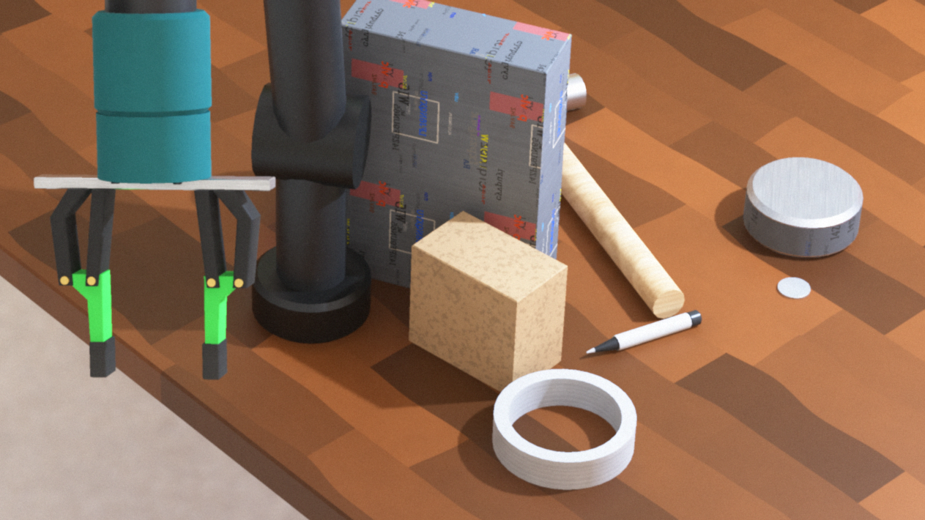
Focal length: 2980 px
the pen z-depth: 2.07 m
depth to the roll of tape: 1.94 m
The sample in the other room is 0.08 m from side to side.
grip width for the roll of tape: 0.09 m
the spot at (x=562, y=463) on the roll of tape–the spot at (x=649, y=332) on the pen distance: 0.17 m
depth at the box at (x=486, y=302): 2 m
